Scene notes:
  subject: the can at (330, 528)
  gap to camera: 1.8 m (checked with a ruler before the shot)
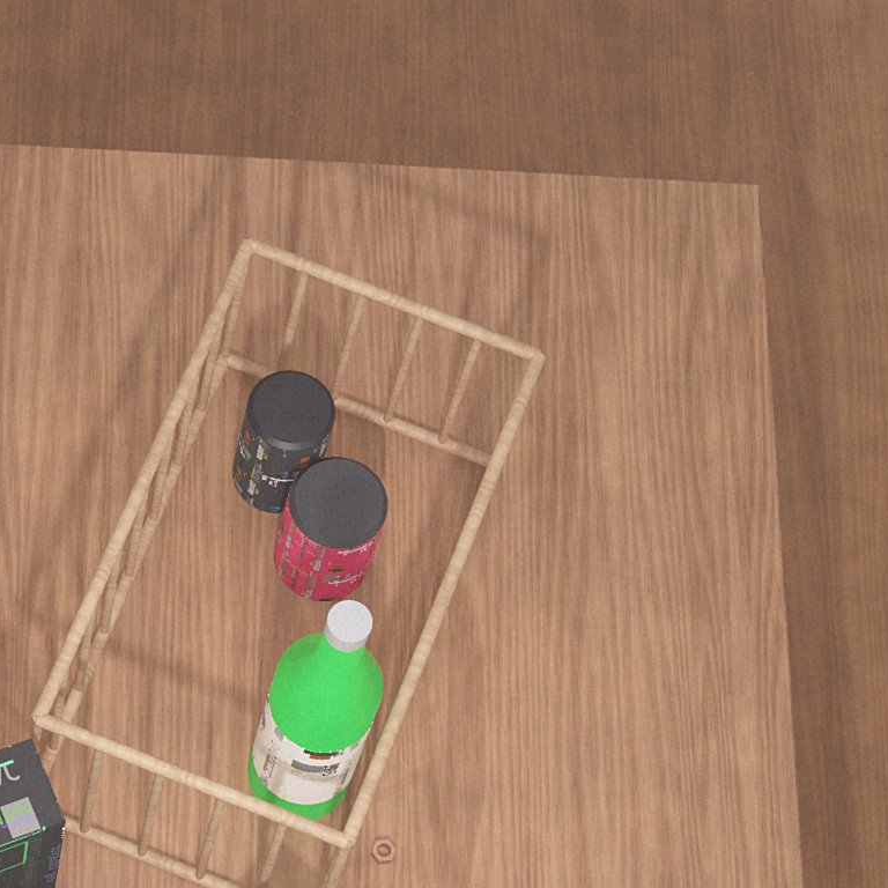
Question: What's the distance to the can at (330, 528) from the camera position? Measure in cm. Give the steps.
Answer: Distance = 180.0 cm (your figure)
Answer: 180.0 cm
